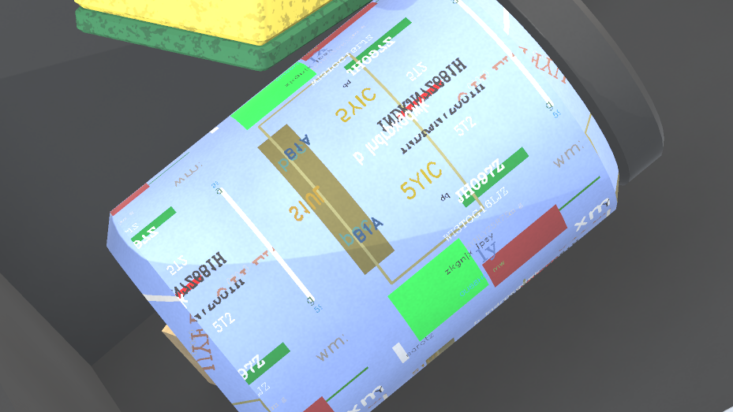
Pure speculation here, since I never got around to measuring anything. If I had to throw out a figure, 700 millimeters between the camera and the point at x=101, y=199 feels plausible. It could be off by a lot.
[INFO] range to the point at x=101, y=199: 582 millimeters
